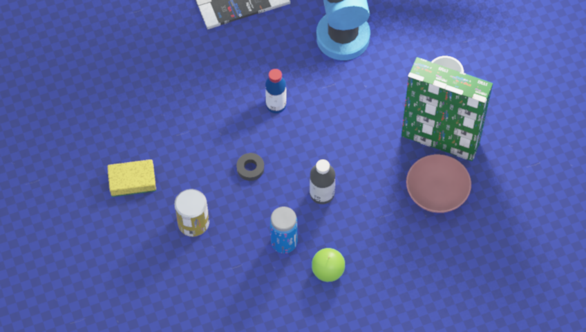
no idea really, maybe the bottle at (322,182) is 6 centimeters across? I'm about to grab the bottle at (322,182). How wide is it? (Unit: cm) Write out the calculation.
Distance from the camera: about 340.9 cm
Endpoints: (309, 182), (334, 182)
Span in pixels = 334 - 309 = 25 px
Focal length: about 1460 px
Physical span = distance from the camera * span in pixels / focal length = 340.9 * 25 / 1460 = 5.8 cm
